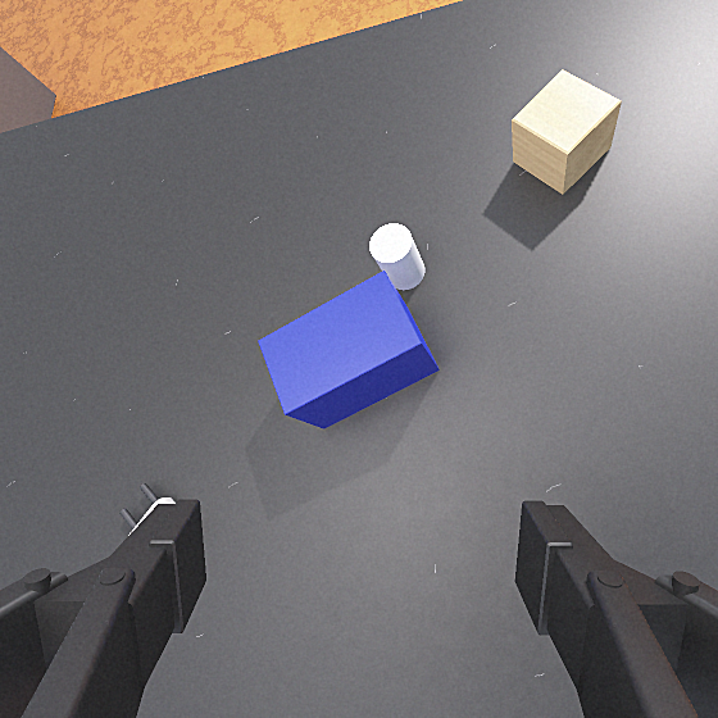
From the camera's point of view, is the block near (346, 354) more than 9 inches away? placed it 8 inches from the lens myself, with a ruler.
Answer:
No
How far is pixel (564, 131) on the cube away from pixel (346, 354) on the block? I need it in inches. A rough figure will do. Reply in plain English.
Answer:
I get 5 inches.
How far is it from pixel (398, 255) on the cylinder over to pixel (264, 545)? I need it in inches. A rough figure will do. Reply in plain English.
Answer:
It comes to 6 inches.
